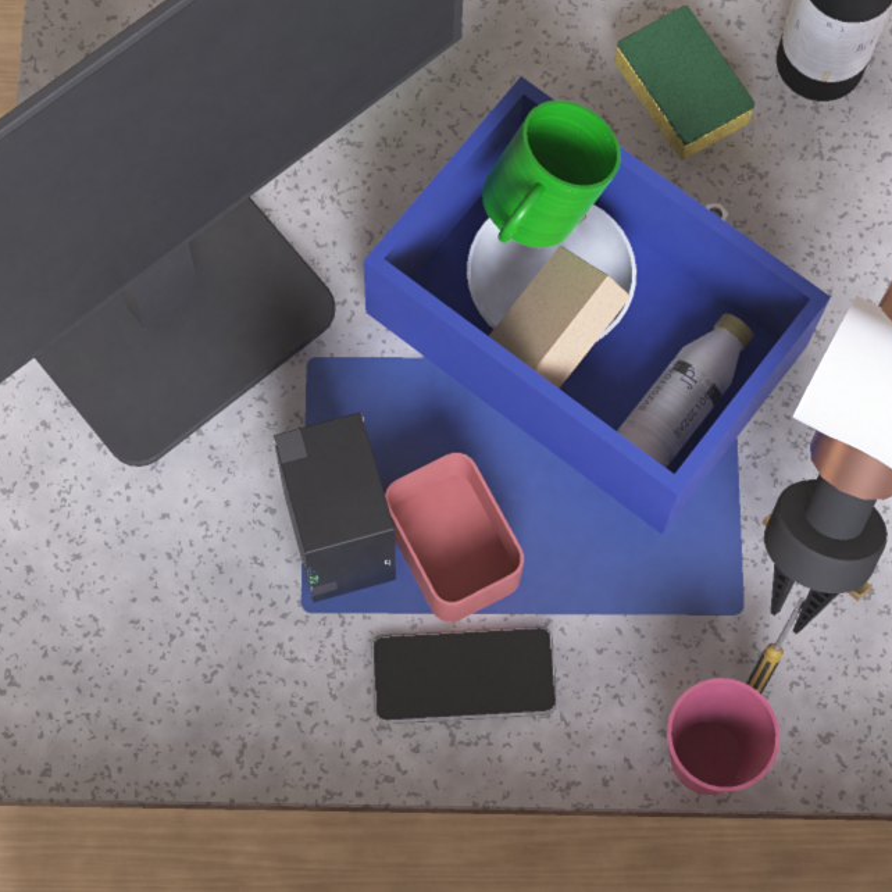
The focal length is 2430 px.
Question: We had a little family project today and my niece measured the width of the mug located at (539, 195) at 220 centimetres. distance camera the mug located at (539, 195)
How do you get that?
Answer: 220 centimetres can't be right, so I'll go by the picture.
True size ≈ 7.7 cm
Edges: (506, 149), (590, 206)
Size in pixels = √((590 − 506)² + (206 − 149)²) = 102 px
Distance = focal length × true size / size in pixels = 2430 × 7.7 / 102 = 183.4 cm
